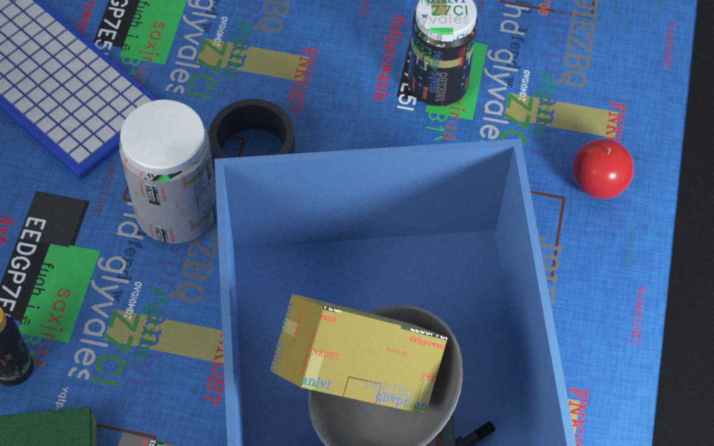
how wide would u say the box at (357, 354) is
roughly 7.5 centimeters
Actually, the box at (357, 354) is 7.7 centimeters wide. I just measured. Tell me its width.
Based on your figure, 7.7 centimeters.
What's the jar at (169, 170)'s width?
9 centimeters
